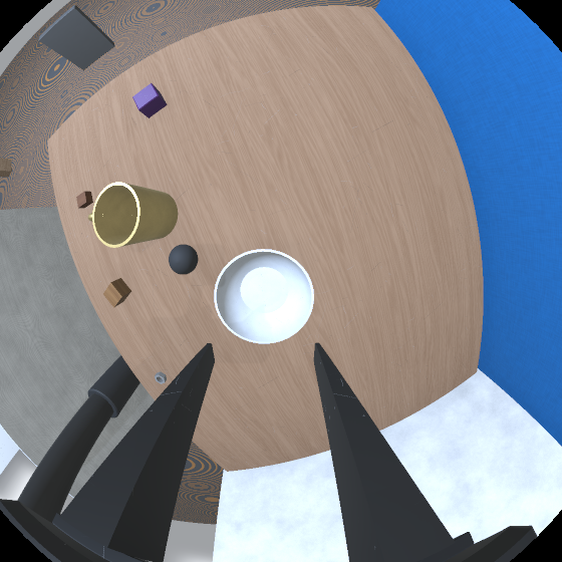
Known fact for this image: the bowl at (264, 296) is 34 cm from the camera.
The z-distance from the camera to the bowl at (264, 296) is 34 cm.
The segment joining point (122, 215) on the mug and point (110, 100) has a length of 26 cm.
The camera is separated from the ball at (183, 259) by 28 cm.
